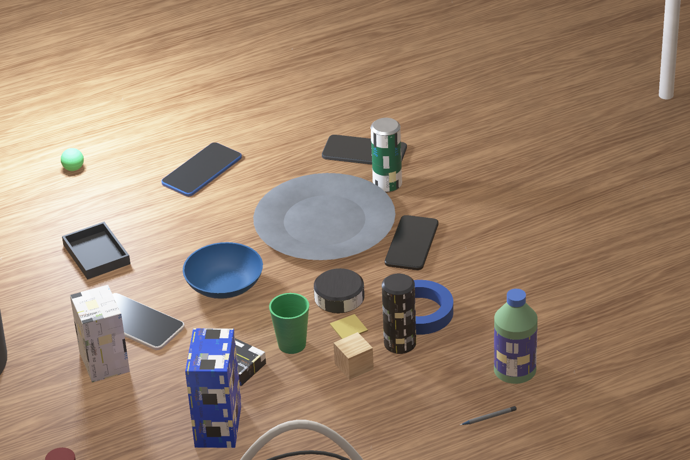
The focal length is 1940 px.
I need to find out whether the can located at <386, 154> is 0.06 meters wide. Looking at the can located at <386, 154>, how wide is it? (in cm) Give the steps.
Distance ~ 347.2 cm
Edges: (372, 155), (400, 154)
Size in pixels = sqrt((400 - 372)**2 + (155 - 154)**2) = 28 px
True size = distance * size in pixels / focal length = 347.2 * 28 / 1940 = 5.0 cm
